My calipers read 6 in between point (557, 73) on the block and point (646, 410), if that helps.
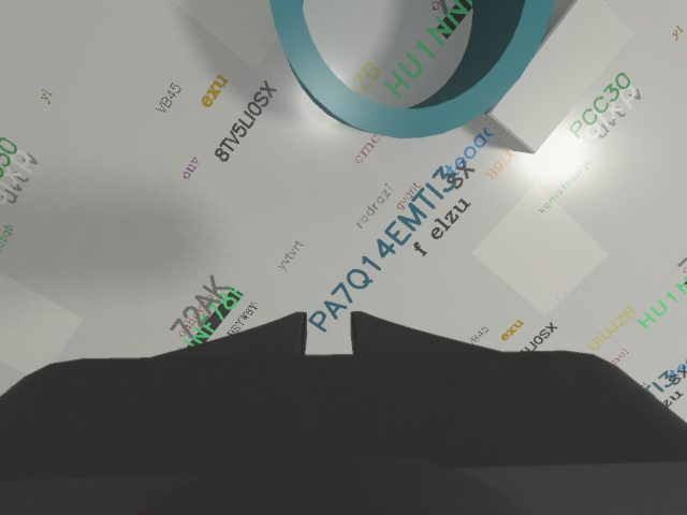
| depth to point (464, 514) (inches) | 1.4 |
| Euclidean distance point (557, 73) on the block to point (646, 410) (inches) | 6 |
